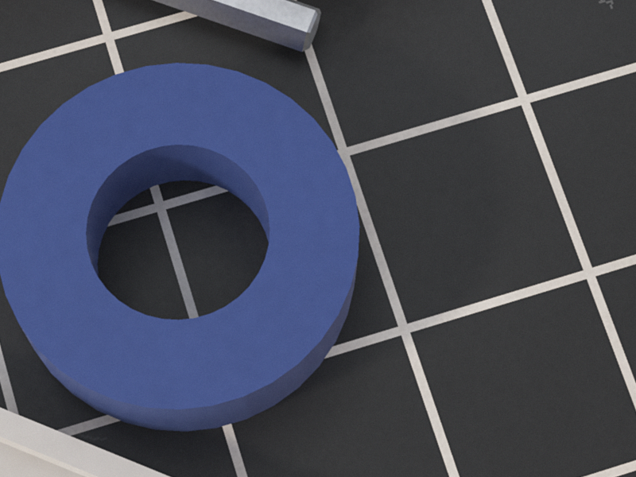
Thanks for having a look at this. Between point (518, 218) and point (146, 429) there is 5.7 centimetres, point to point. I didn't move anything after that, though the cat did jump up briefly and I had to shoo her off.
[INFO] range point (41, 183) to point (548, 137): 6.9 centimetres
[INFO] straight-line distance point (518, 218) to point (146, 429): 5.7 centimetres
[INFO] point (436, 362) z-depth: 23 centimetres
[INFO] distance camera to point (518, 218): 23.6 centimetres
